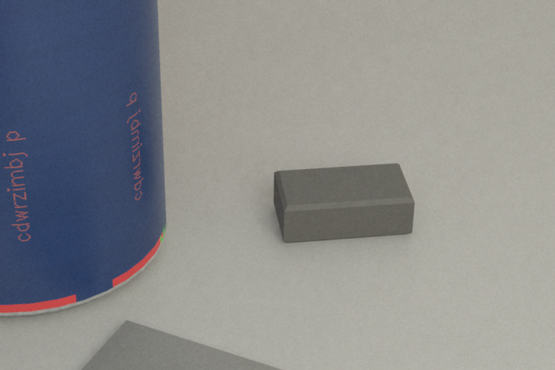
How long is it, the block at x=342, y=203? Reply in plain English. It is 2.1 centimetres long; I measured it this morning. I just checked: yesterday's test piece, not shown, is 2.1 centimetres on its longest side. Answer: No need to estimate: it's 2.1 centimetres.
